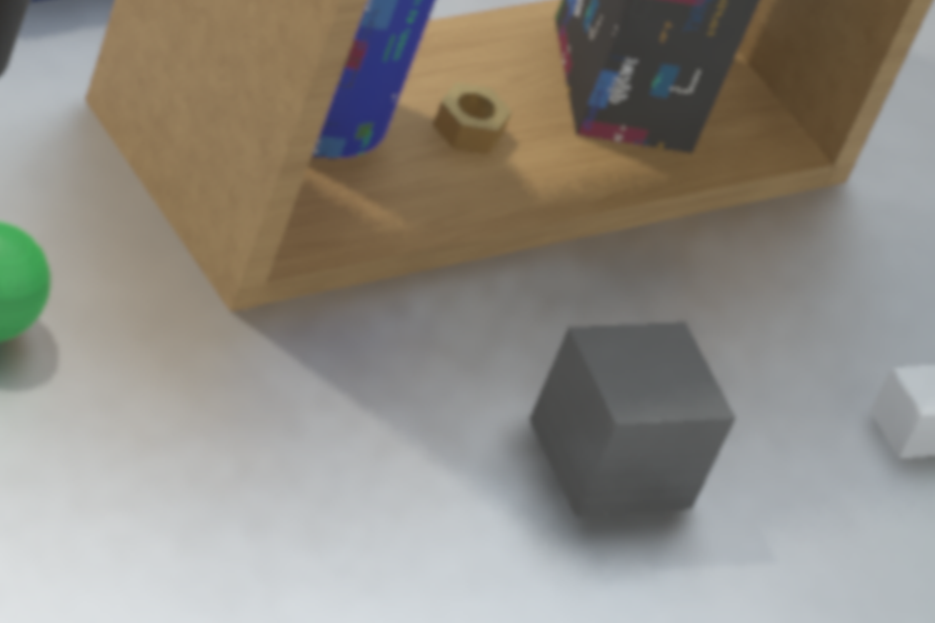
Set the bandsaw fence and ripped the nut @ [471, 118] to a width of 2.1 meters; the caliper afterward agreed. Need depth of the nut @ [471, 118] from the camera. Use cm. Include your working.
2.1 meters can't be right, so I'll go by the picture.
Physical size ≈ 3.4 cm
Opposite edges: (441, 106), (504, 131)
Size in the image = √((504 − 441)² + (131 − 106)²) = 68 px
Focal length ≈ 4000 px
Depth = focal length × physical size / size in the image = 4000 × 3.4 / 68 = 200.0 cm
